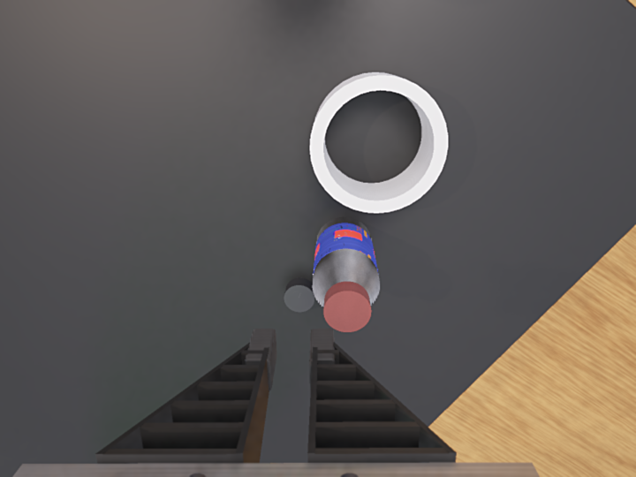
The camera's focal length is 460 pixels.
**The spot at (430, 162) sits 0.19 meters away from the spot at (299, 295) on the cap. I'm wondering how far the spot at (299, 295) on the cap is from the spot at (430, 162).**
0.19 meters

